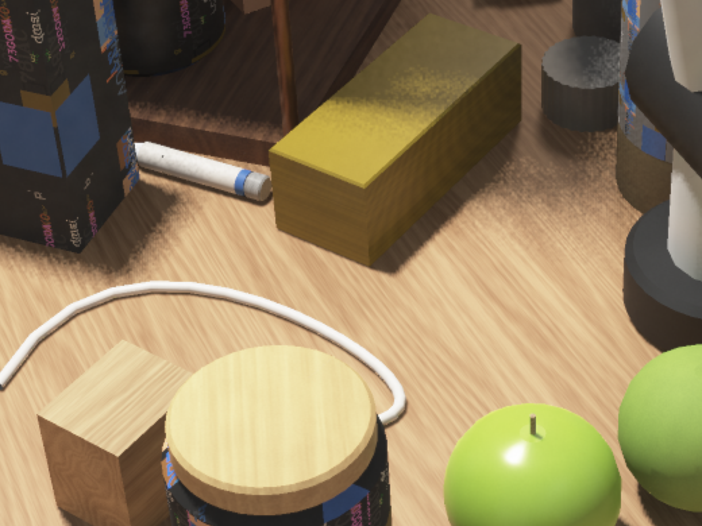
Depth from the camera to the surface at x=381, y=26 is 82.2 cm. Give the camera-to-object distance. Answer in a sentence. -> The answer is 82.2 cm.
